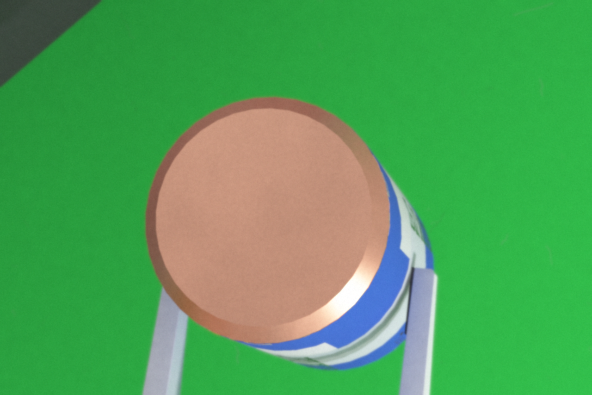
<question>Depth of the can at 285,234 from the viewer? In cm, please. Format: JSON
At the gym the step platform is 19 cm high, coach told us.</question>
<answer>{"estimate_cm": 43.9}</answer>
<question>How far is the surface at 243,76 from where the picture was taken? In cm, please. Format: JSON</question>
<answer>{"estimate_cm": 74.1}</answer>
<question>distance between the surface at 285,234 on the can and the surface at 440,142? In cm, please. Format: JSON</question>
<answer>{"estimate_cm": 30.9}</answer>
